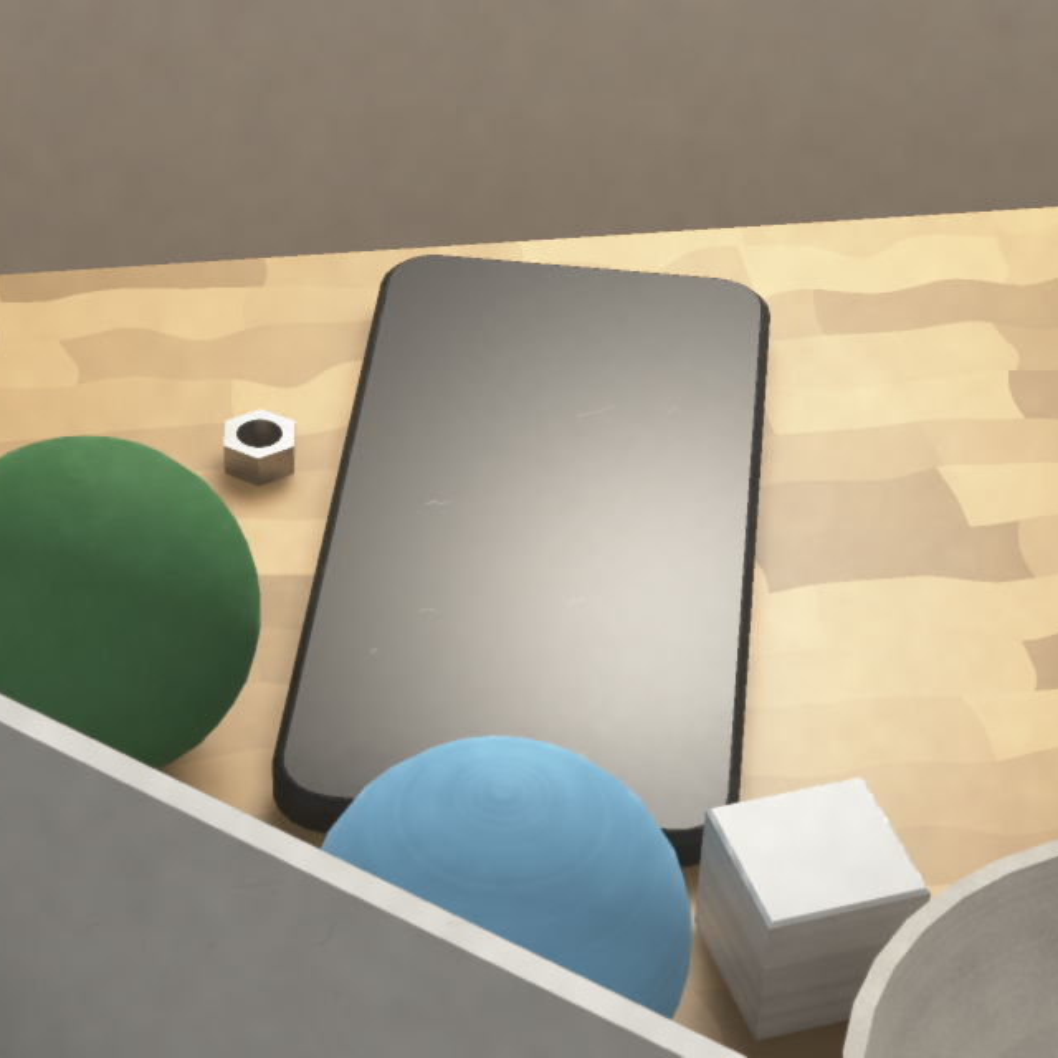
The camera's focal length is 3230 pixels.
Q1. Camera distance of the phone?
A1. ~57.2 centimeters

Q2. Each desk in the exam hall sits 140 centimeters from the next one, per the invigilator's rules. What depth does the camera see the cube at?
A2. ~47.9 centimeters

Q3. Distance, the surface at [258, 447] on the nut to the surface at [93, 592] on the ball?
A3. ~11.2 centimeters

